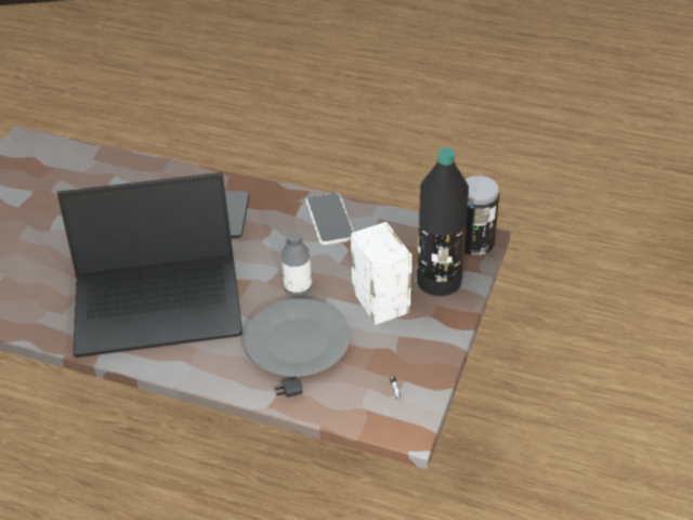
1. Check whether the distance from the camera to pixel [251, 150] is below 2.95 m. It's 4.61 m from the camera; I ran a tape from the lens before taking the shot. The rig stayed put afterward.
No.
